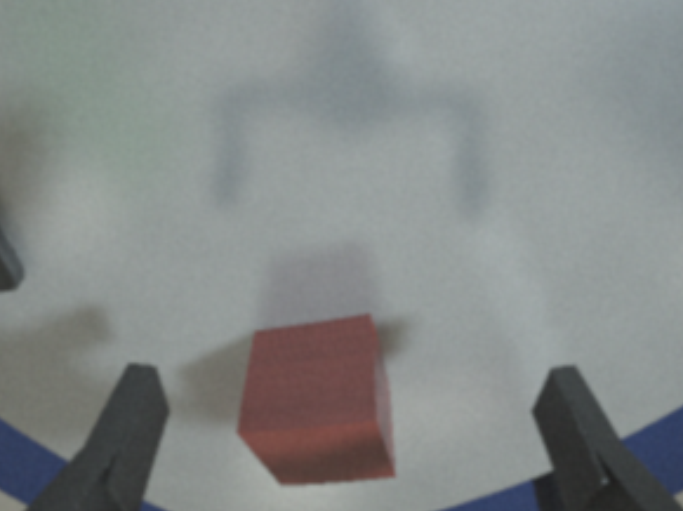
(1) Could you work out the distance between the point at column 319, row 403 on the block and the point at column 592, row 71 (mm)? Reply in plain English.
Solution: Straight-line distance, the point at column 319, row 403 on the block to the point at column 592, row 71: 133 millimeters.
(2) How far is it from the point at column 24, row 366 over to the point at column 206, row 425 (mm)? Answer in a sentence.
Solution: Measured point to point, the point at column 24, row 366 and the point at column 206, row 425 are 107 millimeters apart.
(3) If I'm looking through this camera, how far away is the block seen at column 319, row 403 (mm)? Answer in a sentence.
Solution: The distance between the lens and the block seen at column 319, row 403 is 145 millimeters.
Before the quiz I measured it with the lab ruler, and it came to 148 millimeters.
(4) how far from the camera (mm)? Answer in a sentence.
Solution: The range from the camera to the block seen at column 319, row 403 is 148 millimeters.
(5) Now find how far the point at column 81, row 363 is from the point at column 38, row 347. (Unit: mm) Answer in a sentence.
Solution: Going straight from the point at column 38, row 347 to the point at column 81, row 363 covers 25 millimeters.
